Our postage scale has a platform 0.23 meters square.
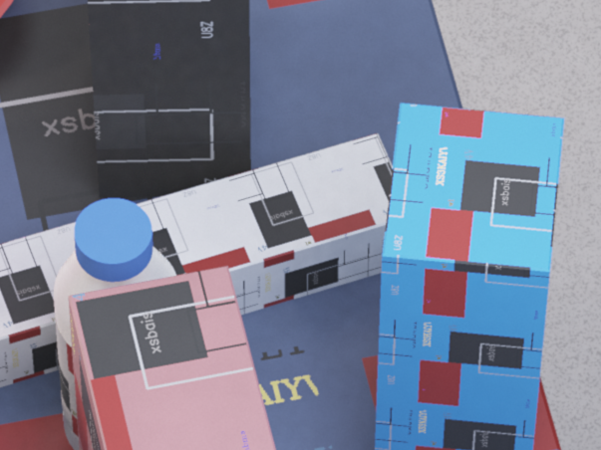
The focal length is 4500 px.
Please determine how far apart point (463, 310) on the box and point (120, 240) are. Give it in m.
Measured point to point, point (463, 310) on the box and point (120, 240) are 0.14 meters apart.
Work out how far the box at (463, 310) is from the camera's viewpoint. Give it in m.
The distance from the camera to the box at (463, 310) is 1.69 meters.
